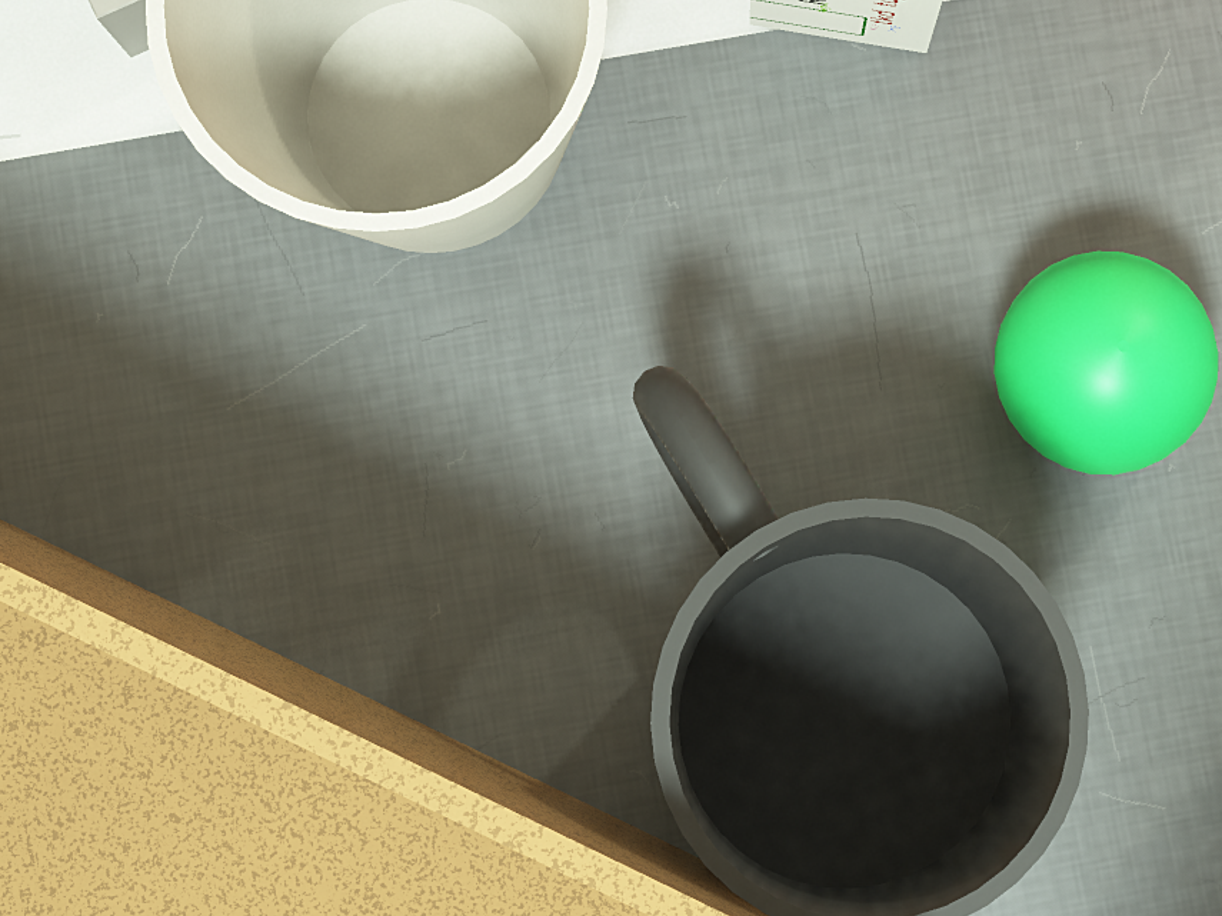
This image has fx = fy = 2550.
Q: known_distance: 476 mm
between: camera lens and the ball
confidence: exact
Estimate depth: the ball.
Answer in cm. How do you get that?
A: Depth ~ 47.6 cm, as given
There's nothing to calculate: the depth is 47.6 cm.
